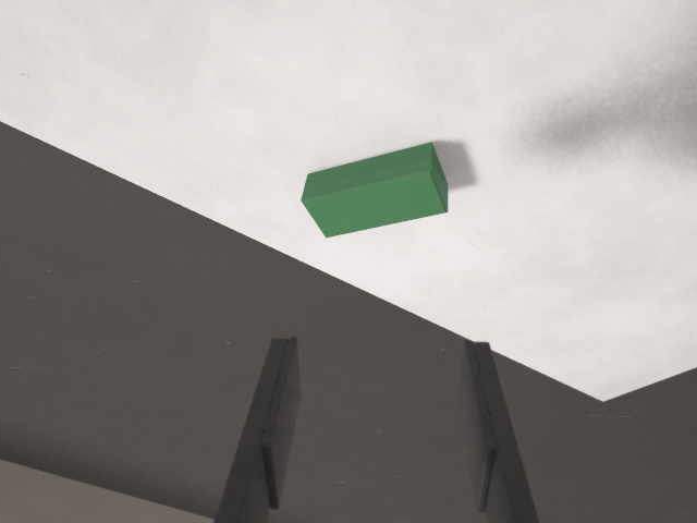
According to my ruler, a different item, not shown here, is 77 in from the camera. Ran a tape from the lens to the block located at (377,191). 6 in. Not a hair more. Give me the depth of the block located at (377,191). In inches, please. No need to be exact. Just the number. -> 6
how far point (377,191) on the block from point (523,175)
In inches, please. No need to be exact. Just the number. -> 2
